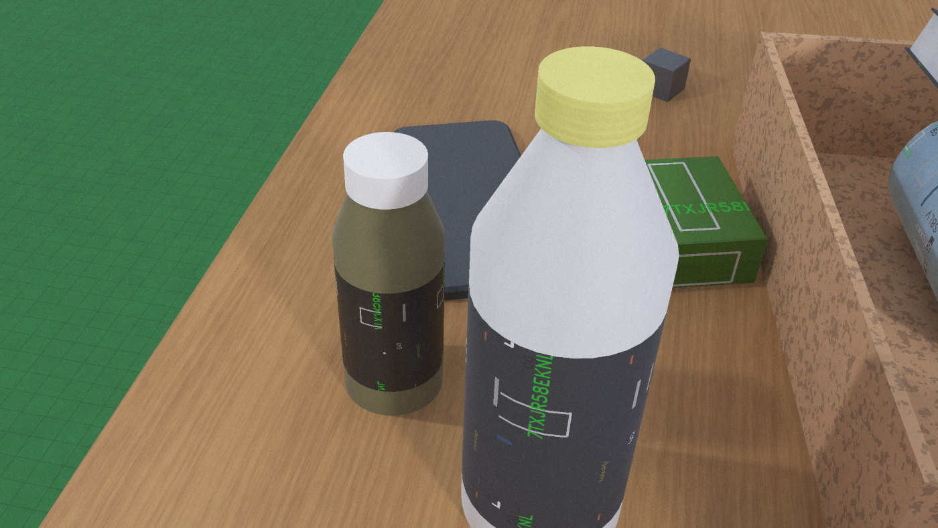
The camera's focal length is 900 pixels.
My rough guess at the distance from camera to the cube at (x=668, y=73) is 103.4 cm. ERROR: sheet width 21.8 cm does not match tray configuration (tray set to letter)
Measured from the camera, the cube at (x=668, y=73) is 57.3 cm away.
